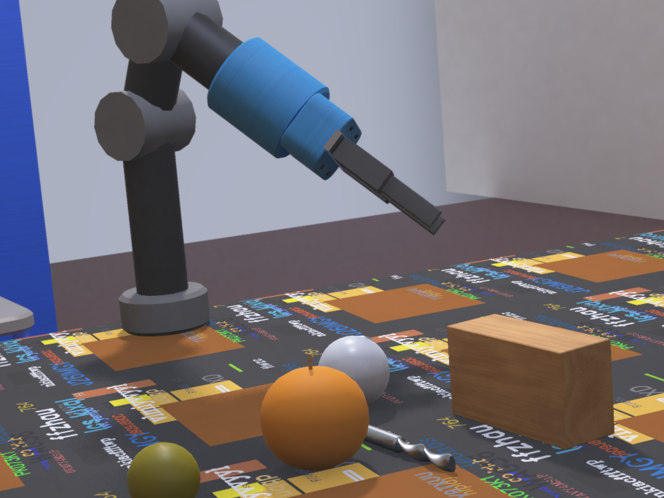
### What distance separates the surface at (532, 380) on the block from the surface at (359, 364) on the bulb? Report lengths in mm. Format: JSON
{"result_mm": 138}

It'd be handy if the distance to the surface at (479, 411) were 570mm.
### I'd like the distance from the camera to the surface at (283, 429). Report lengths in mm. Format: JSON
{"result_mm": 838}

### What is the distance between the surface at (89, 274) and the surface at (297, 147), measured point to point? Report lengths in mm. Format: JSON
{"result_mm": 4158}

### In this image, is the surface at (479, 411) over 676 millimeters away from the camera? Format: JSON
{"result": true}

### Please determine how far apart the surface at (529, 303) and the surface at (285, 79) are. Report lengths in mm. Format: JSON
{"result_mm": 336}

